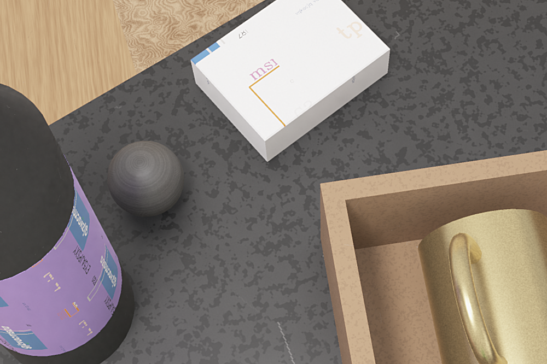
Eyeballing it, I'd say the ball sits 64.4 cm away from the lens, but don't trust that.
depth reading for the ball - 56.4 cm
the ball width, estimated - 4.2 cm
